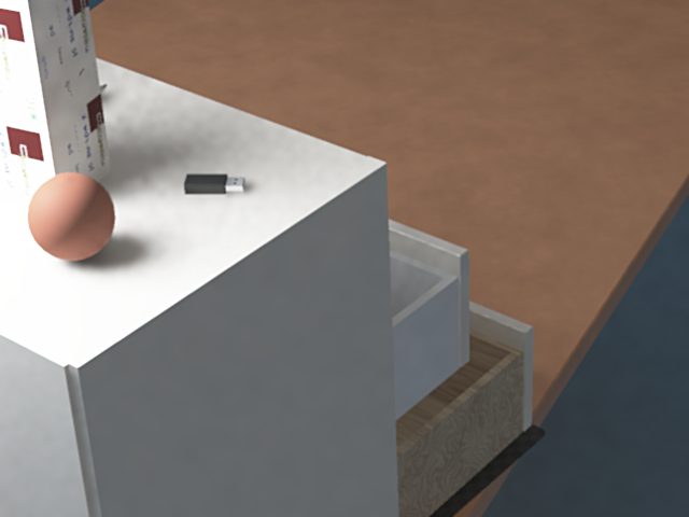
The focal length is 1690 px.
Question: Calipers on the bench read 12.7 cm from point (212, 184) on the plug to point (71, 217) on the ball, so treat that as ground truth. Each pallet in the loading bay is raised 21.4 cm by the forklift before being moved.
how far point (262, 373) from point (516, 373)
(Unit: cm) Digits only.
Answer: 41.4

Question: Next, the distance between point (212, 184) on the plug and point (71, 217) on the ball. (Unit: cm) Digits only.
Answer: 12.7

